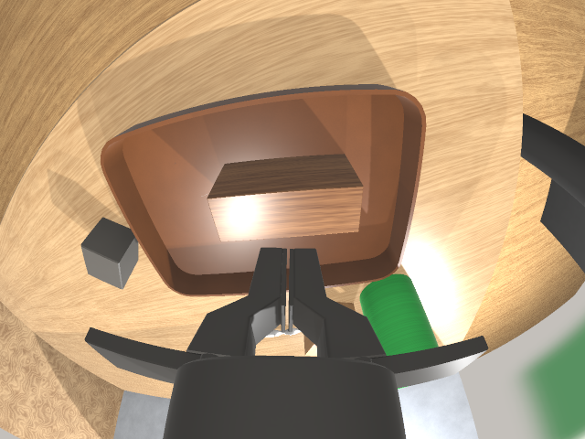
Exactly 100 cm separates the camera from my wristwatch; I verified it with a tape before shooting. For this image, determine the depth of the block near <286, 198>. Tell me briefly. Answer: Somewhere near 12.9 cm.
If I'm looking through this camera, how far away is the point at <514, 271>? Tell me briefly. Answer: I'd estimate 135.5 cm.
